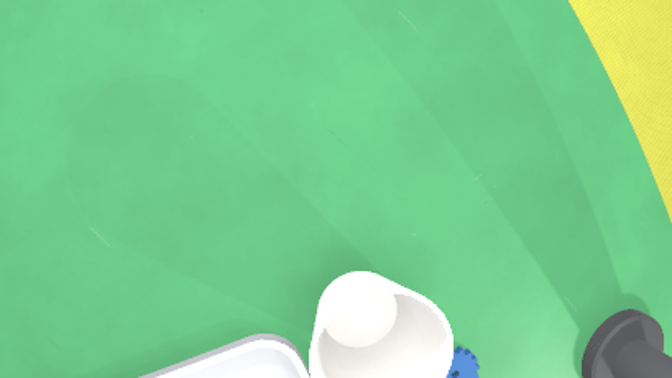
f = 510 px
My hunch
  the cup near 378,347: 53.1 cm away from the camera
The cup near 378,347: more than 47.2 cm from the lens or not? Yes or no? No
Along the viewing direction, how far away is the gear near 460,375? 38 cm
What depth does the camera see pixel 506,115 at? 36.7 cm
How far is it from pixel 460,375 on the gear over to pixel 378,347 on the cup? 7.7 cm
